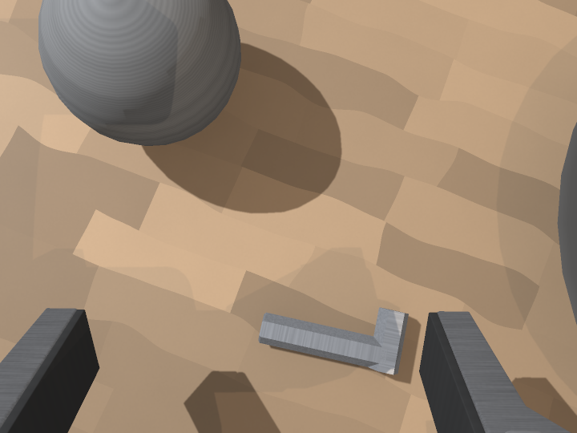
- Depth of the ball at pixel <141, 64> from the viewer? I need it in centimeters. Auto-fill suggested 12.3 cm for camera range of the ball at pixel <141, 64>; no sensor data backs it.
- 11.7cm.
